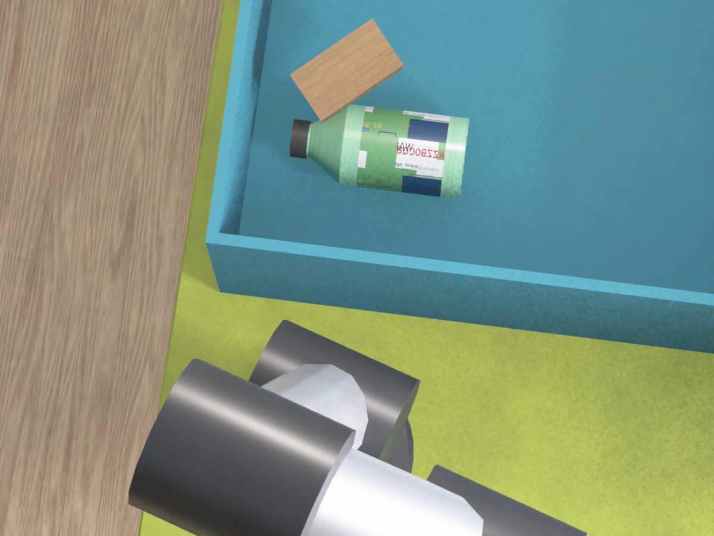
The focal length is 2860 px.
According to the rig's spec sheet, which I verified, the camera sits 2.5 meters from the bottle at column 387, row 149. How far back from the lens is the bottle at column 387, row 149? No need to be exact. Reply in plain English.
2.5 meters from the camera.
